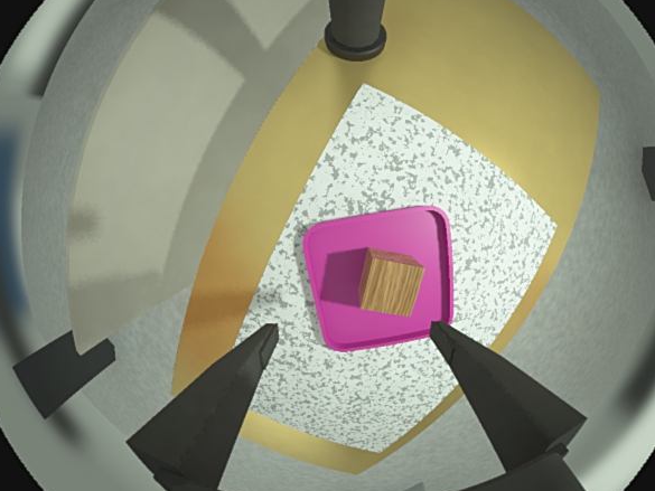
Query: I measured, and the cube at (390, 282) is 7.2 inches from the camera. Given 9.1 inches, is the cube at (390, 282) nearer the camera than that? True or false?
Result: True
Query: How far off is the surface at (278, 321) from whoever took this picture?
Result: The camera is 9.8 inches from the surface at (278, 321).
